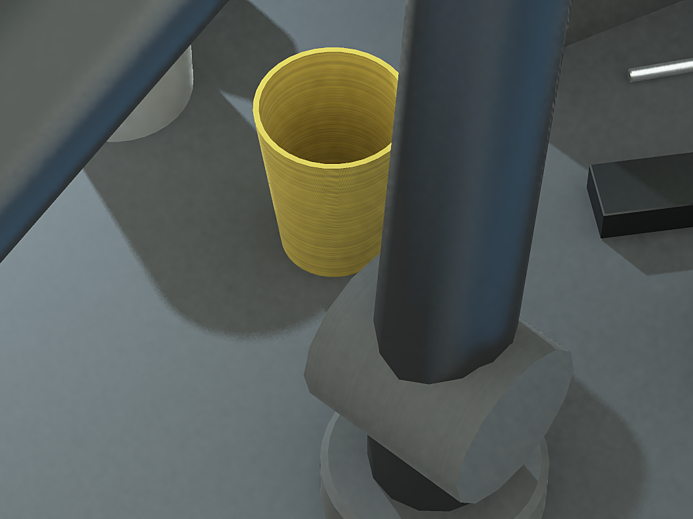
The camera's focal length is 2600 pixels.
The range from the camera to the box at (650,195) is 141.2 centimeters.
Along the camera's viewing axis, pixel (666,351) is 137.5 centimeters out.
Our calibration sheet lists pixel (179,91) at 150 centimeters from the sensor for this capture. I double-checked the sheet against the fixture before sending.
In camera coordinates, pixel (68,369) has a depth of 140.4 centimeters.
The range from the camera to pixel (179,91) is 150 centimeters.
